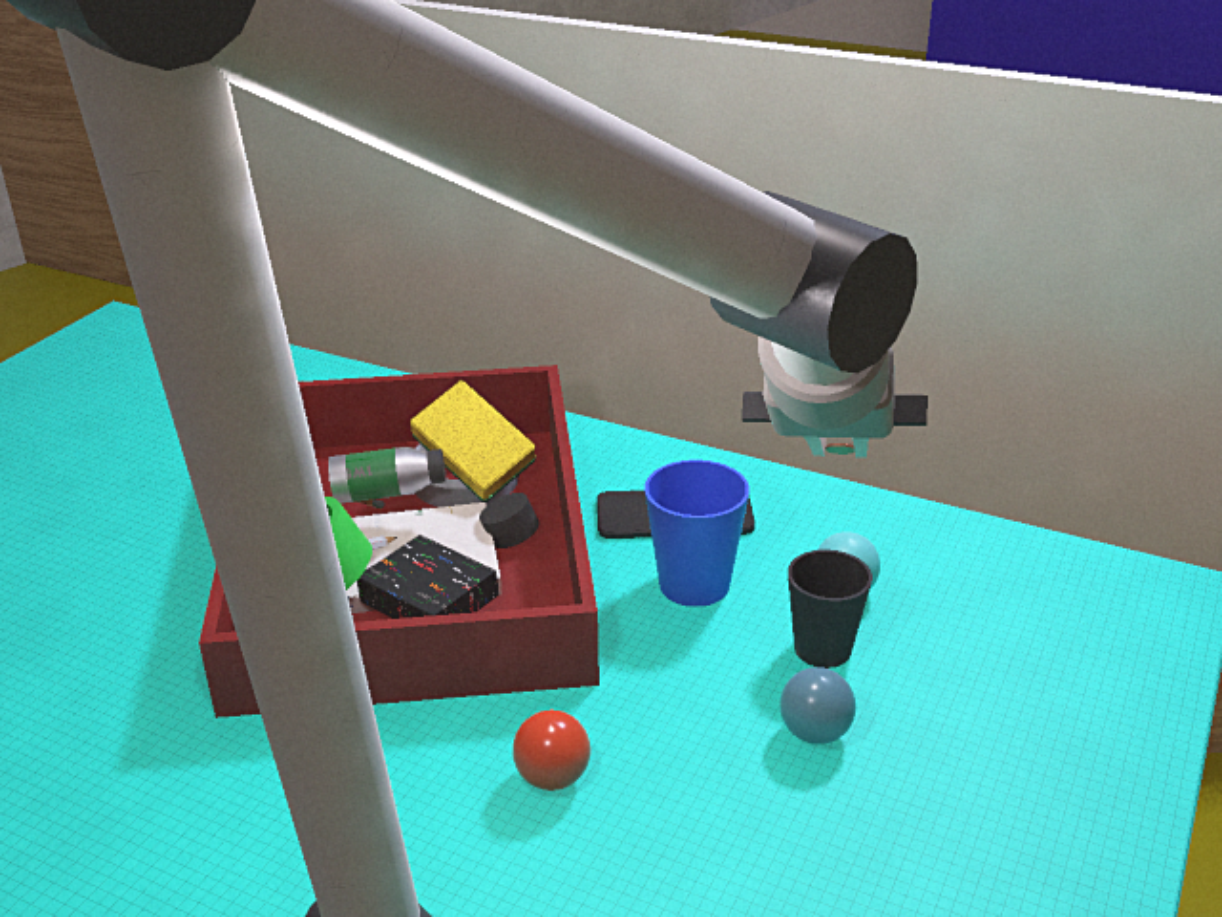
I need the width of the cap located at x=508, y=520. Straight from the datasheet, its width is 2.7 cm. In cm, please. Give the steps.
Actual span ~ 2.7 cm (given)
Answer: 2.7 cm
